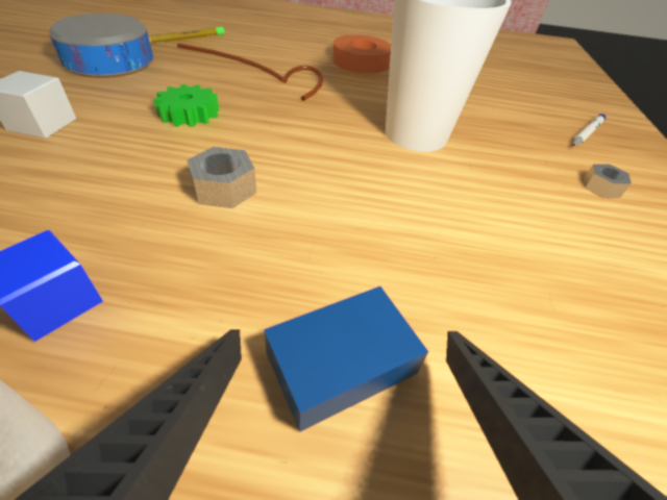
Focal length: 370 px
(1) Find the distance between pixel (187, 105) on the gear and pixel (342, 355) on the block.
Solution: Pixel (187, 105) on the gear and pixel (342, 355) on the block are 253 millimeters apart.
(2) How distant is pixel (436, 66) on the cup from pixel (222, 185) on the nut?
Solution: From pixel (222, 185) on the nut to pixel (436, 66) on the cup it is 165 millimeters.
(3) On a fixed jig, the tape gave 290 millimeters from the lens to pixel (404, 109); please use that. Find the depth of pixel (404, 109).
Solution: The range from the camera to pixel (404, 109) is 290 millimeters.
